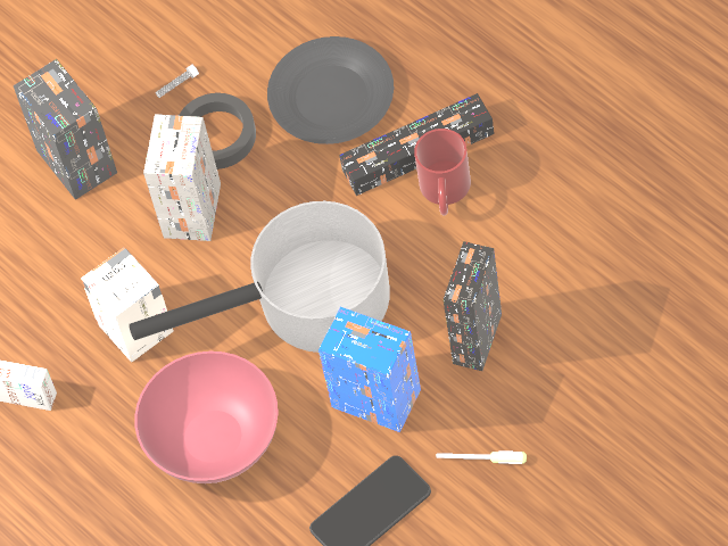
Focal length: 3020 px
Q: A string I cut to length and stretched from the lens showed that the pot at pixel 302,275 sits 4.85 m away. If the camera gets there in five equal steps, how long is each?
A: 0.97 m.
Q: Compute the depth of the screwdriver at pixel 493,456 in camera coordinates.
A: 4.65 m.
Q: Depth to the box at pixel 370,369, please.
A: 4.54 m.
